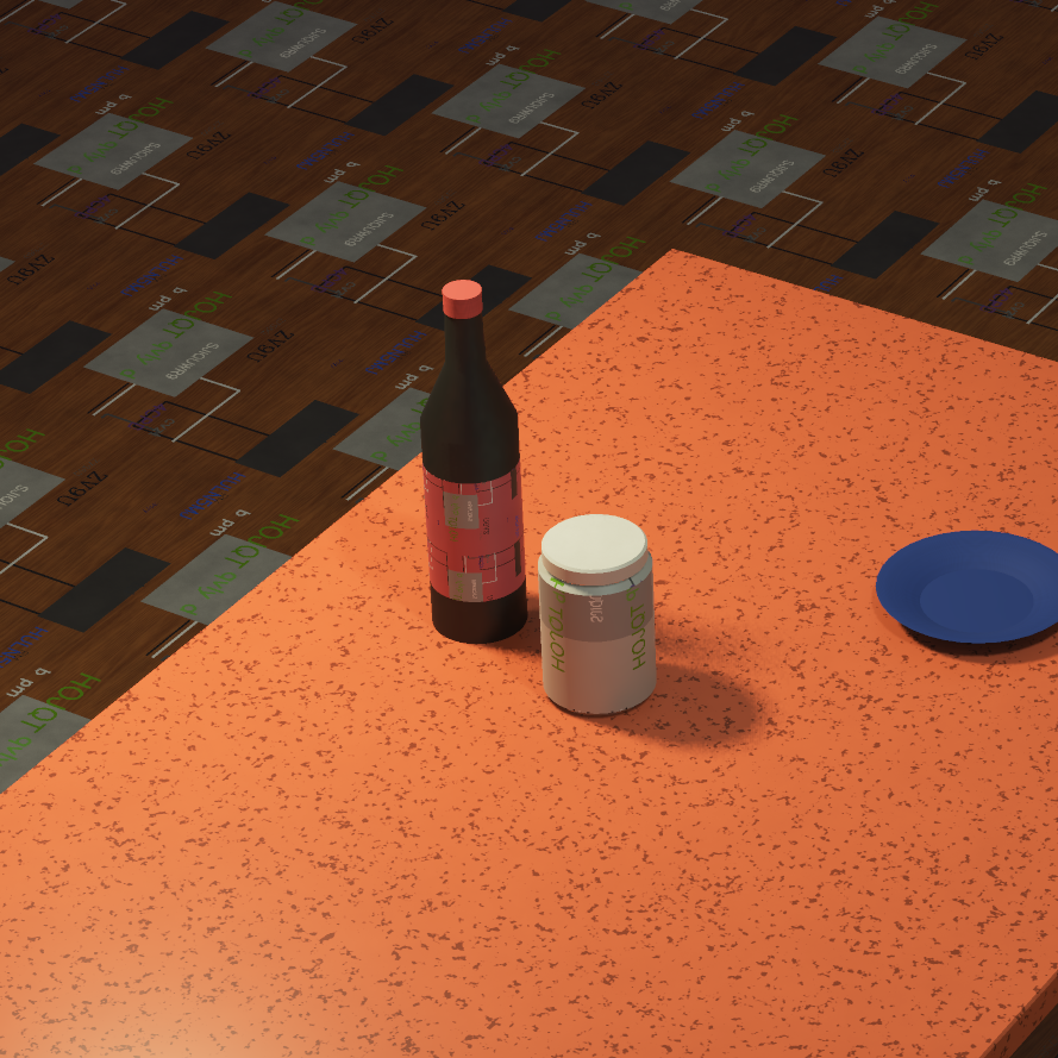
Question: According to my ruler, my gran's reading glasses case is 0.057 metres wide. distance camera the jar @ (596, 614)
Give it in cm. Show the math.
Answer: Physical size ≈ 8.6 cm
Edges: (540, 616), (653, 612)
Apparent size = sqrt((653 - 540)^2 + (616 - 612)^2) = 113 px
Focal length ≈ 4940 px
Depth = focal length * physical size / apparent size = 4940 * 8.6 / 113 = 376.0 cm
